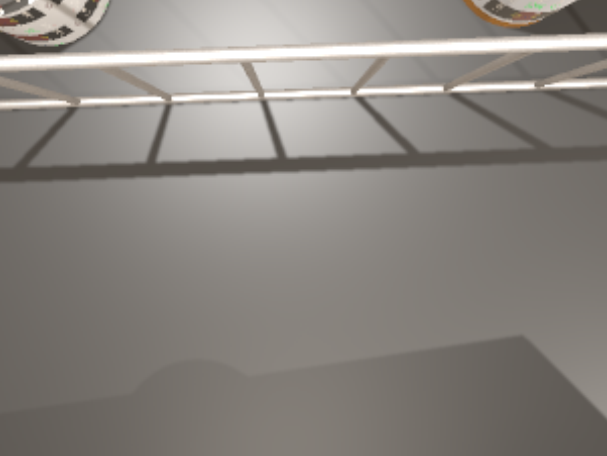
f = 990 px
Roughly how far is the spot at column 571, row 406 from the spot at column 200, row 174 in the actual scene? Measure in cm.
approx. 21.9 cm
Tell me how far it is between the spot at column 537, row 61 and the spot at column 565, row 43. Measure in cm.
approx. 20.2 cm
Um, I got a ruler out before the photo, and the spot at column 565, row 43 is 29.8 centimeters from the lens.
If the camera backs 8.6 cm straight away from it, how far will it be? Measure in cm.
38.4 cm
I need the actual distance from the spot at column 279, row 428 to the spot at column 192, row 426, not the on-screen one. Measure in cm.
approx. 4.3 cm
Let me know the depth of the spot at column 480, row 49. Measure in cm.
approx. 29.8 cm
